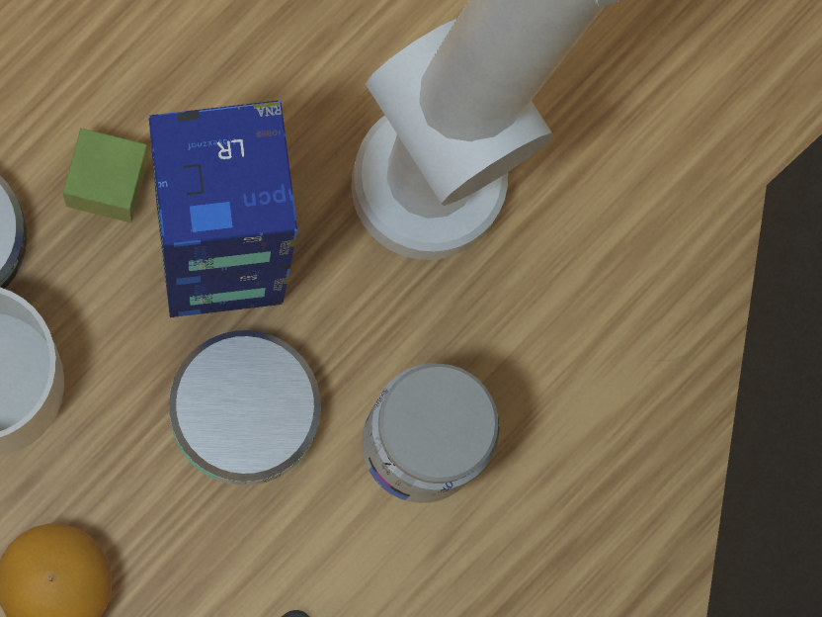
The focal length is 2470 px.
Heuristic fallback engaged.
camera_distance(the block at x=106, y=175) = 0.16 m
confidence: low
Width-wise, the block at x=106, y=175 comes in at 0.04 m.
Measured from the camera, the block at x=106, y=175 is 1.4 m away.
